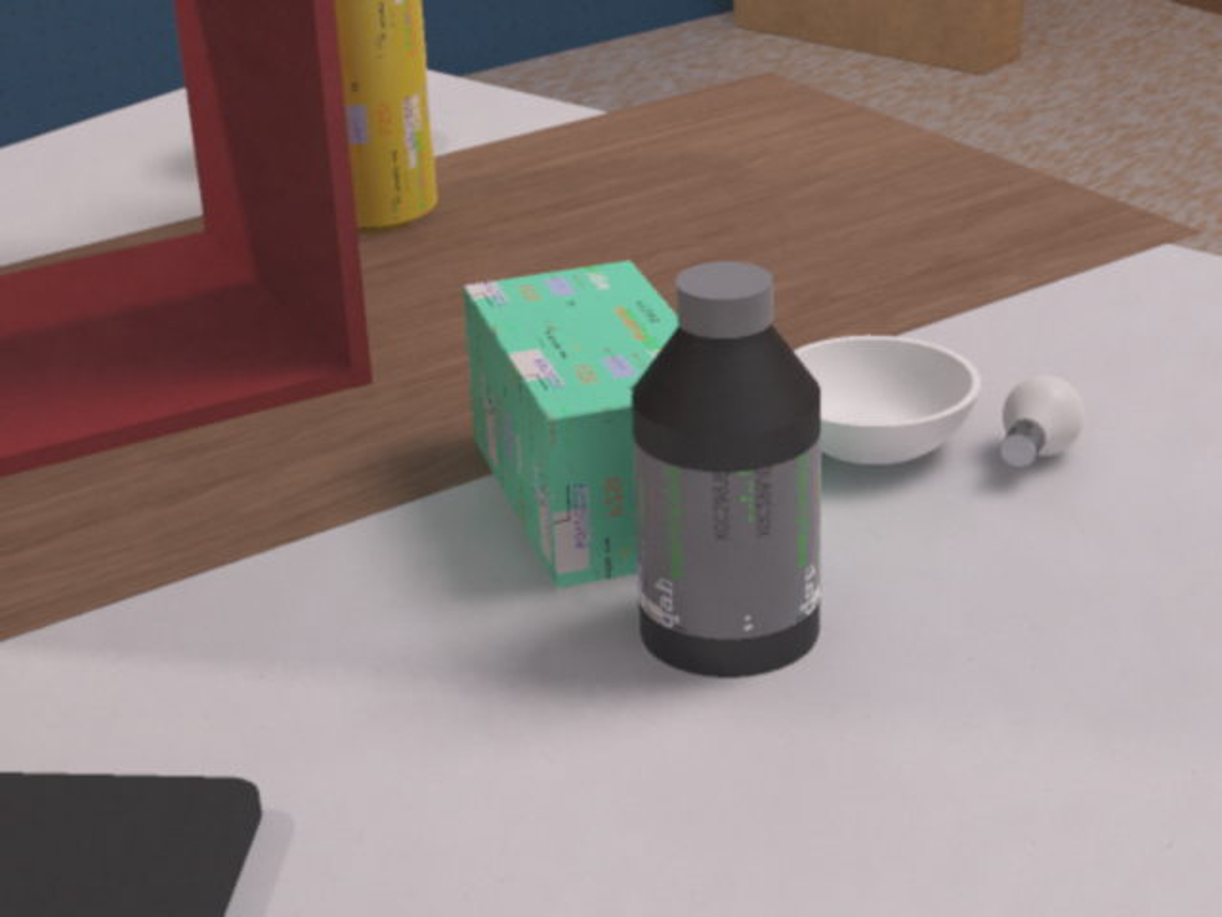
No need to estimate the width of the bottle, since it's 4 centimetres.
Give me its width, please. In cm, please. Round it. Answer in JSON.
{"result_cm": 4}

